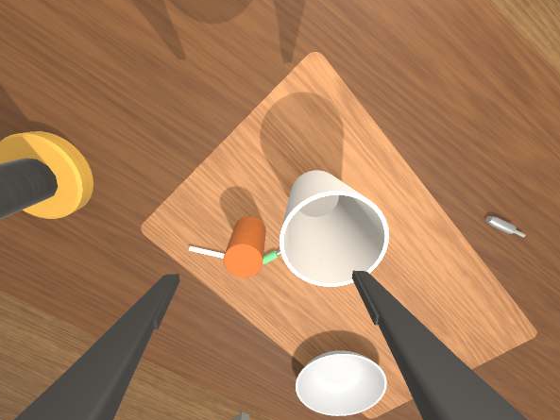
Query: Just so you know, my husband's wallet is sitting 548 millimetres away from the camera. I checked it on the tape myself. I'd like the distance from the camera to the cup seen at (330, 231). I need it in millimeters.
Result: 265 millimetres
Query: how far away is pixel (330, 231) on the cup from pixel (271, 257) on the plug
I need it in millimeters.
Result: 81 millimetres
